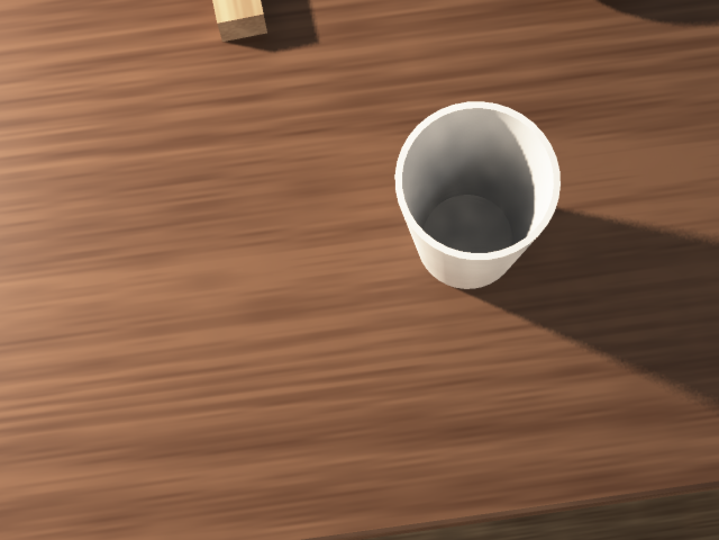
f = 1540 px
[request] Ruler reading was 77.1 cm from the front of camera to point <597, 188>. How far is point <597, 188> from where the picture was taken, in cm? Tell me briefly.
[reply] Point <597, 188> has a depth from the camera of 77.1 cm.
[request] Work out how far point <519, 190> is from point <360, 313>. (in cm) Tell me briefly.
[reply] Point <519, 190> and point <360, 313> are 10.1 cm apart.
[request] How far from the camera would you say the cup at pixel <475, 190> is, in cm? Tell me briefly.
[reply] Measured from the camera, the cup at pixel <475, 190> is 76.2 cm away.
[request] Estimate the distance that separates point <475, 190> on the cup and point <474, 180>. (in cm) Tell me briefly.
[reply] The Euclidean distance from point <475, 190> on the cup to point <474, 180> measures 1.2 cm.
